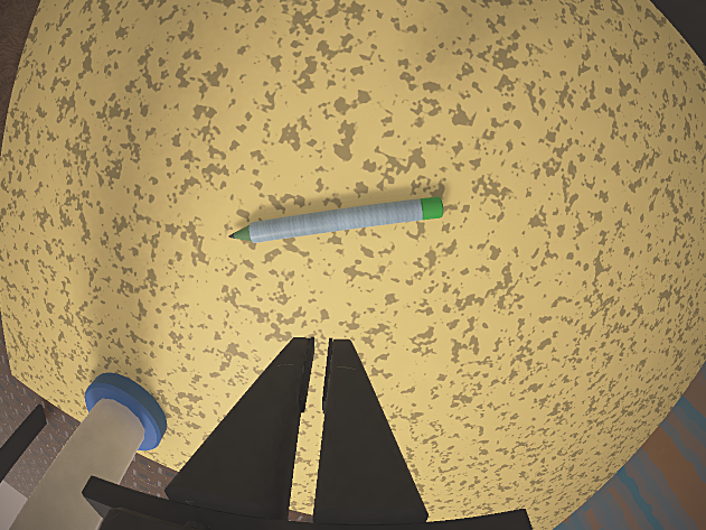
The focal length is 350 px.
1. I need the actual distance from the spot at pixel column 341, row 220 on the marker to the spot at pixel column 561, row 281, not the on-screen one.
~17.6cm
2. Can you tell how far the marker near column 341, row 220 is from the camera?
~20.9cm
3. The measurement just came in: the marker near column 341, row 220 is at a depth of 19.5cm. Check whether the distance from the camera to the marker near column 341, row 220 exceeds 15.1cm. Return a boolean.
true
